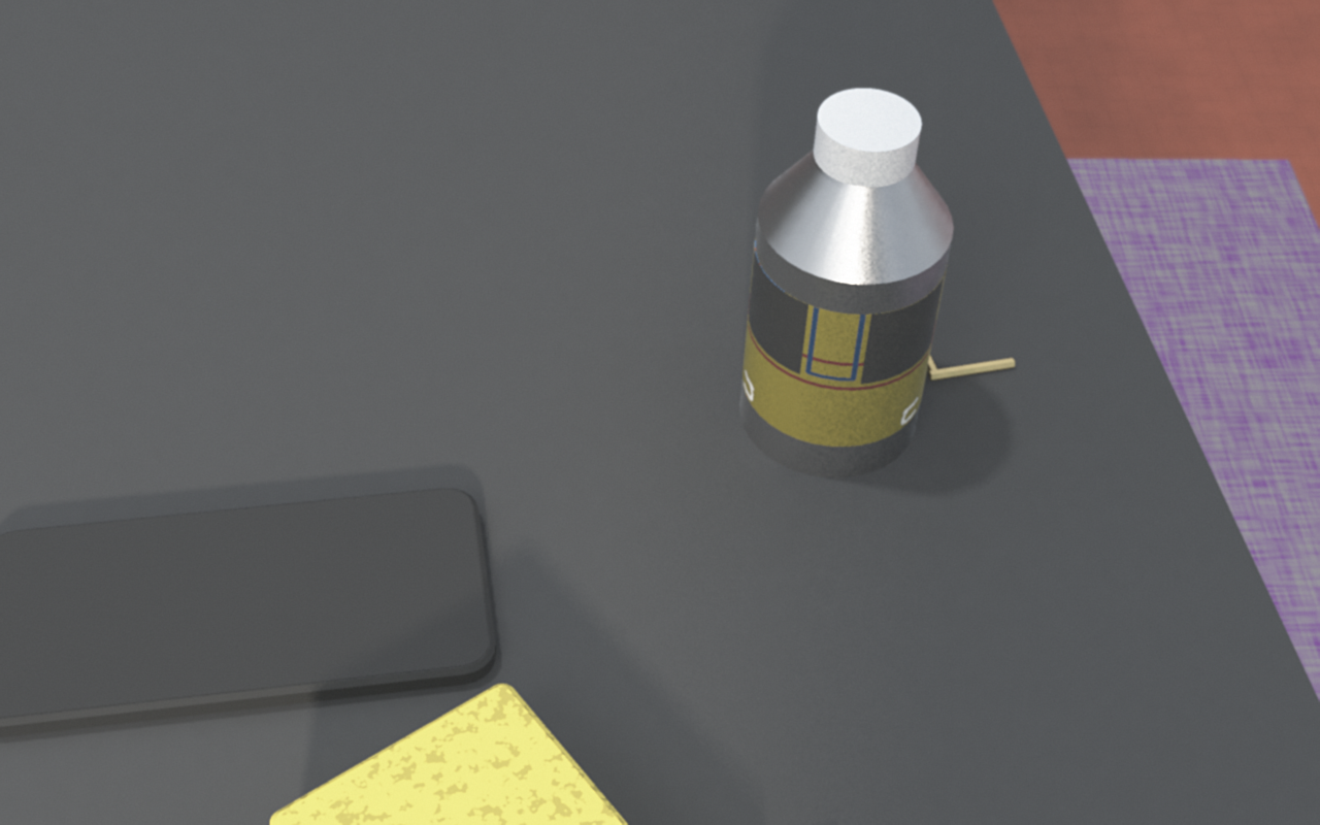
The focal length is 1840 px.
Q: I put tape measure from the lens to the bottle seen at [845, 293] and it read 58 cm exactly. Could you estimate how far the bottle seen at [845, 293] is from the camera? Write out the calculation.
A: Depth = 58.0 cm, as given
No estimate is needed, so the answer is 58.0 cm.
